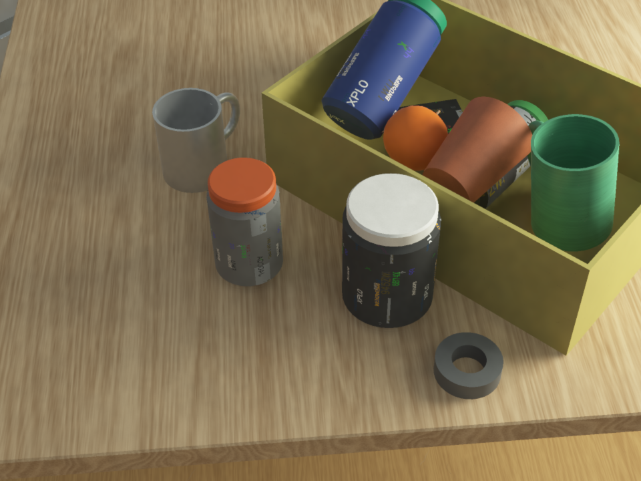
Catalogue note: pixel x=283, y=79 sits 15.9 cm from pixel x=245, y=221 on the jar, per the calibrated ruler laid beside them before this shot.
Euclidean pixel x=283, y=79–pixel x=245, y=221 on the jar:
15.9 cm
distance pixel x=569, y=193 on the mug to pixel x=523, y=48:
21.5 cm
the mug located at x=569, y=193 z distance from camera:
75.9 cm
